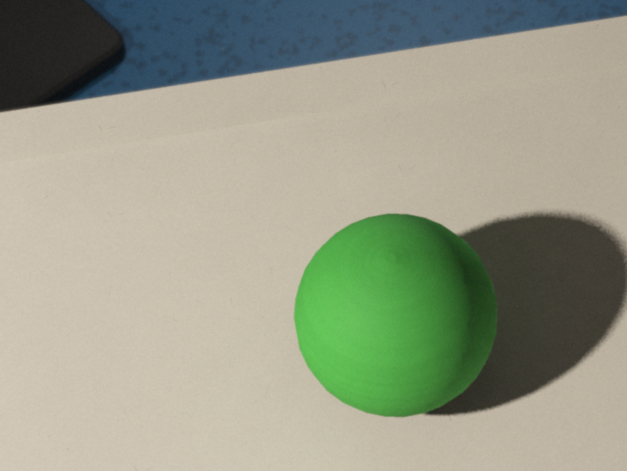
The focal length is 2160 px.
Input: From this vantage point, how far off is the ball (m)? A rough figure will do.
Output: 0.4 m.
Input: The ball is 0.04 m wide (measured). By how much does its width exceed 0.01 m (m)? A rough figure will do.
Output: 0.03 m.
